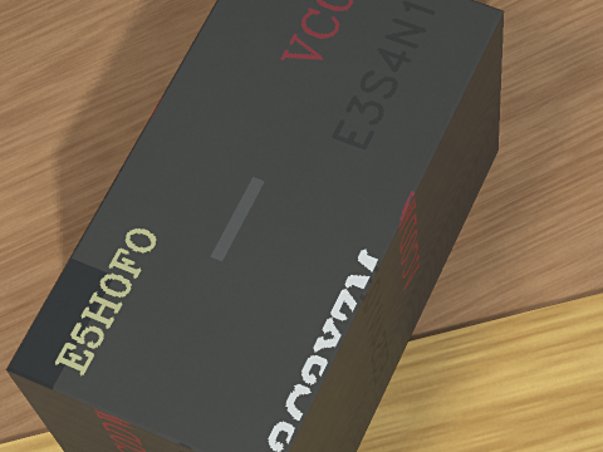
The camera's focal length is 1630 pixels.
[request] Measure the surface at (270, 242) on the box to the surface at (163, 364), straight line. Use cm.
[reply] About 3.9 cm
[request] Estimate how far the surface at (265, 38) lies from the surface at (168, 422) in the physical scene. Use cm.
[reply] About 10.3 cm
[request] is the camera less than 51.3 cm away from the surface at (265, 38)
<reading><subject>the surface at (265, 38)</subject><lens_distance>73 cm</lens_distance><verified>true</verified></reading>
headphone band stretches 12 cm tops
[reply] No
